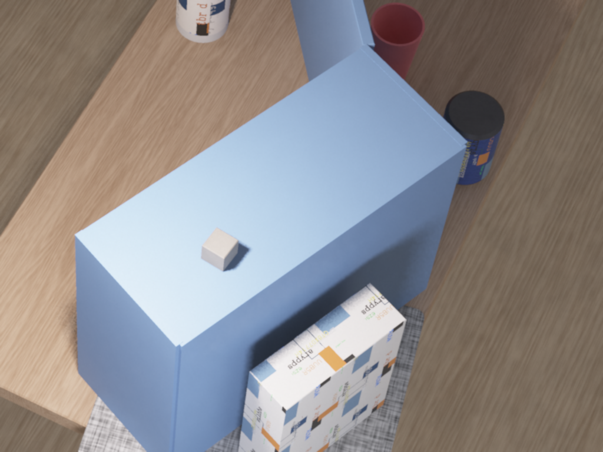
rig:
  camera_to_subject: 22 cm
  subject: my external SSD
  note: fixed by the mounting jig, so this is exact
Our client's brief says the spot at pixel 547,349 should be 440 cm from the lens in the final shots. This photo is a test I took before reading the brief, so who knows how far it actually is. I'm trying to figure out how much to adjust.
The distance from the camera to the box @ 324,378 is 208 cm.
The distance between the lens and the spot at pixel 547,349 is 342 cm.
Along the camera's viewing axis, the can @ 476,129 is 238 cm out.
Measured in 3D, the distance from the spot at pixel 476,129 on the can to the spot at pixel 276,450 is 50 cm.
